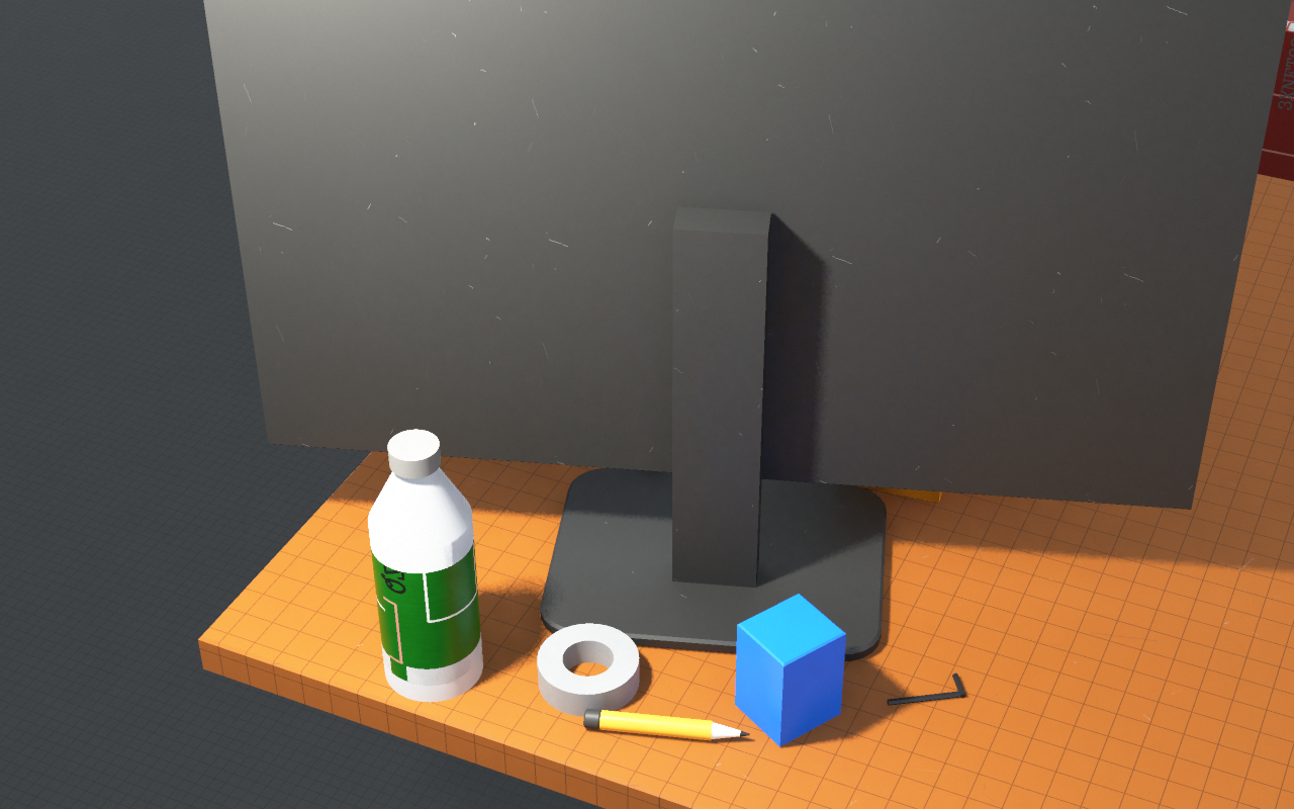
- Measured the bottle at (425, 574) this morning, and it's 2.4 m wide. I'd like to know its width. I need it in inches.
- It looks closer to 2.4 inches, so I'd double-check that 2.4 m.
